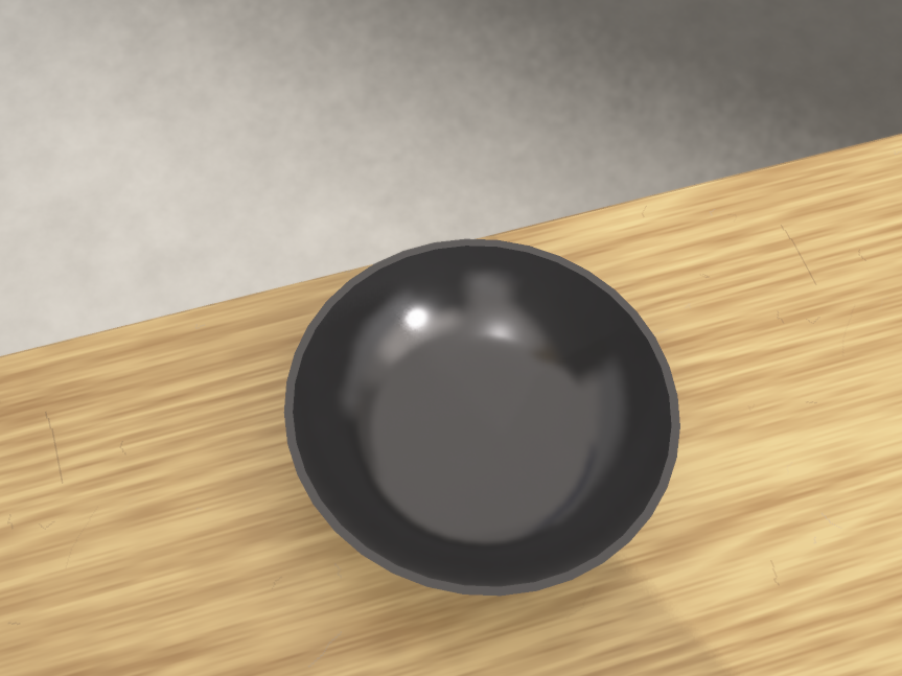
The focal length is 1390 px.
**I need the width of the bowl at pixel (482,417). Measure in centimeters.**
Approximately 13.4 cm

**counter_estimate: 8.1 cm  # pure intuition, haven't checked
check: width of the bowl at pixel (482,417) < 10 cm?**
No

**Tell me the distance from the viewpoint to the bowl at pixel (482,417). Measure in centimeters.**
Approximately 50.9 cm

